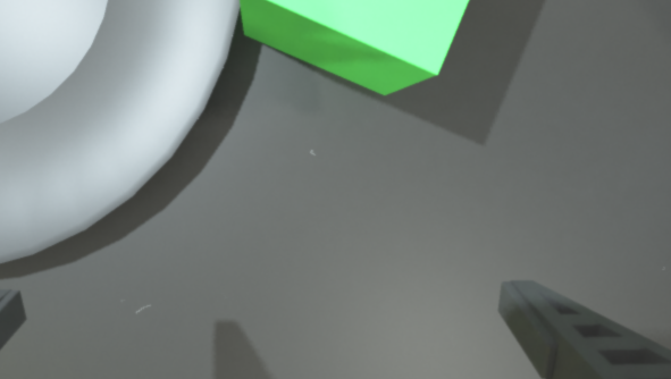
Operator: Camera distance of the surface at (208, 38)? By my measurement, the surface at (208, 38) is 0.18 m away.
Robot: 0.18 m.
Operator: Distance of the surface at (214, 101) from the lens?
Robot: 0.198 m.
